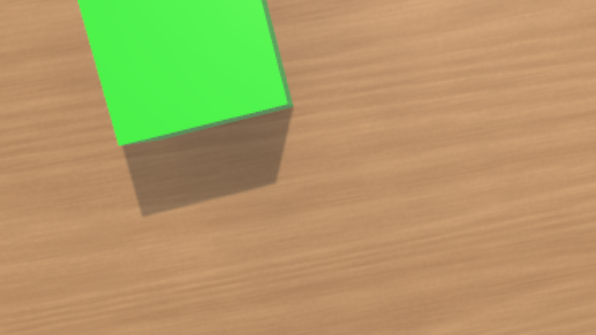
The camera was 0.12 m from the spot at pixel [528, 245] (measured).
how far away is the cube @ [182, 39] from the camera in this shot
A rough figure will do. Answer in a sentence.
The range from the camera to the cube @ [182, 39] is 0.09 m.
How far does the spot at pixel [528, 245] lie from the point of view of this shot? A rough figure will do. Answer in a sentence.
Measured from the camera, the spot at pixel [528, 245] is 0.12 m away.
